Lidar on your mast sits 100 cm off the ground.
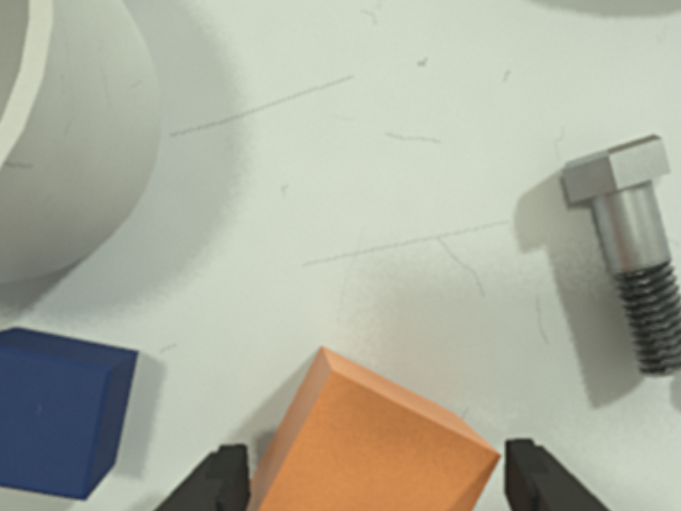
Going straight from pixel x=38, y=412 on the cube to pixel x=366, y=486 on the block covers 7.4 cm.
